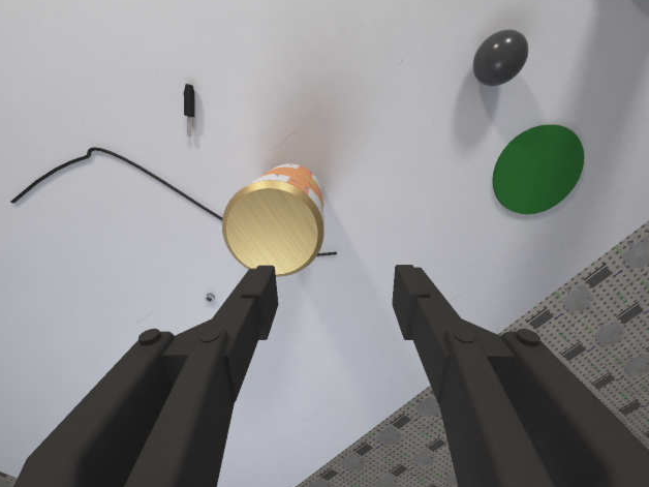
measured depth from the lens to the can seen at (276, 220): 7 inches
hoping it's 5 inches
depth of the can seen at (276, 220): 7 inches
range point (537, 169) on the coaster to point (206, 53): 13 inches
